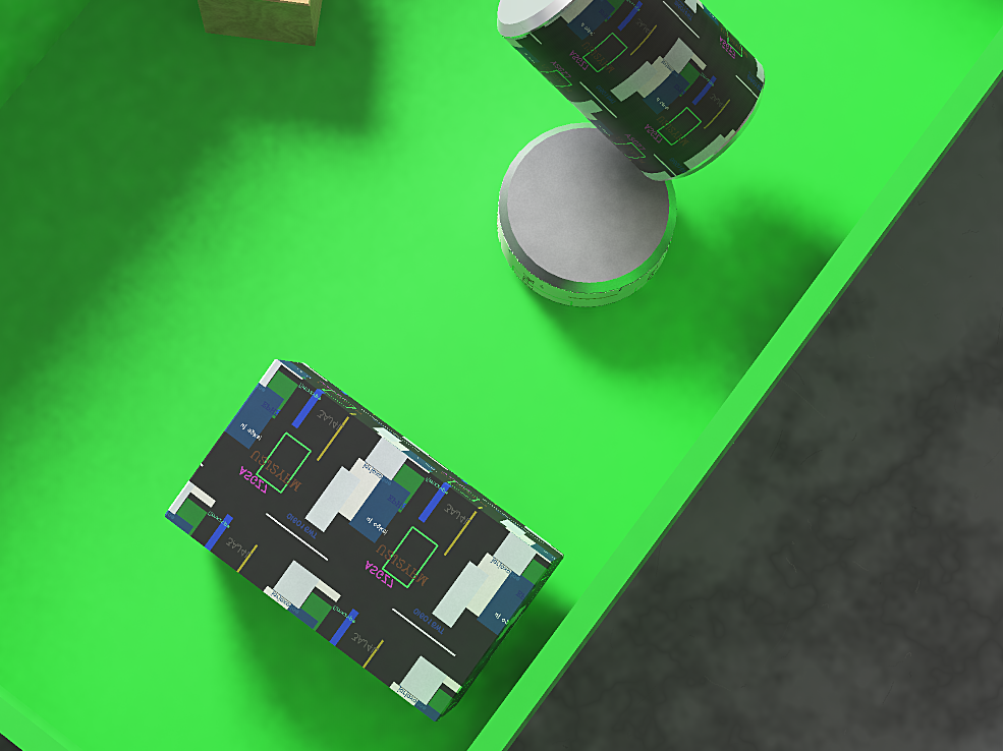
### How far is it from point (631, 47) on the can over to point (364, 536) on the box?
about 24.7 cm

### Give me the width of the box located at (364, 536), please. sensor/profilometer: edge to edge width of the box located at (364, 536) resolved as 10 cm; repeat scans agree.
10 cm

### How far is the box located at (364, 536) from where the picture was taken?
about 112.5 cm

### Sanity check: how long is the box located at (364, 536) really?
about 16.6 cm

